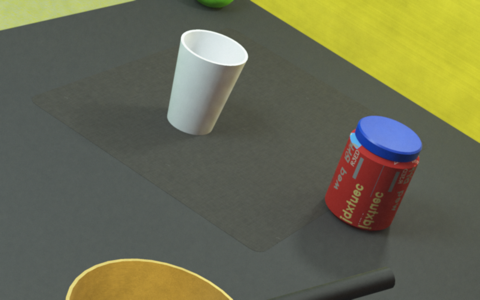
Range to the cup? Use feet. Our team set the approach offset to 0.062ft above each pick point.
4.9
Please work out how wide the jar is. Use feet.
0.3
